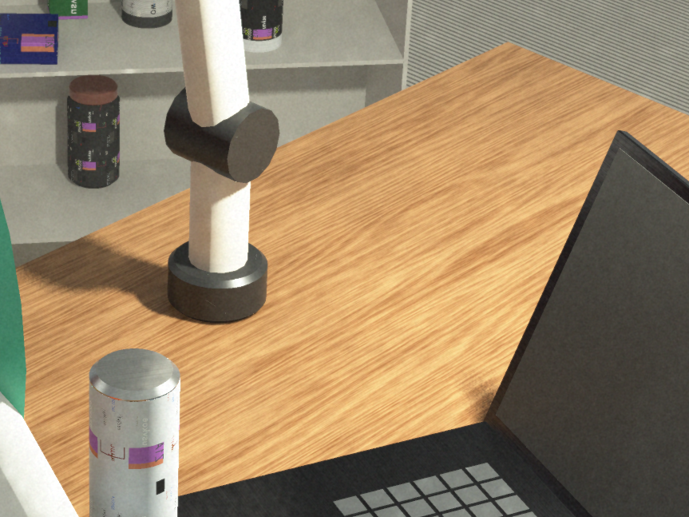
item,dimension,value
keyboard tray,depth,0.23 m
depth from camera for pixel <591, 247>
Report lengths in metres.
Approximately 1.5 m.
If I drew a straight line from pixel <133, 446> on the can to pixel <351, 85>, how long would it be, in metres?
Approximately 1.7 m.
